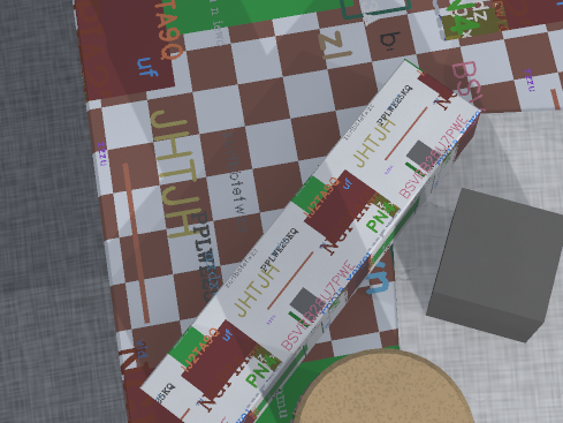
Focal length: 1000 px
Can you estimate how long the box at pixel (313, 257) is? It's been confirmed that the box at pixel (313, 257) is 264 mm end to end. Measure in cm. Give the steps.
True span ≈ 26.4 cm (from the question)
No estimate is needed, so the answer is 26.4 cm.
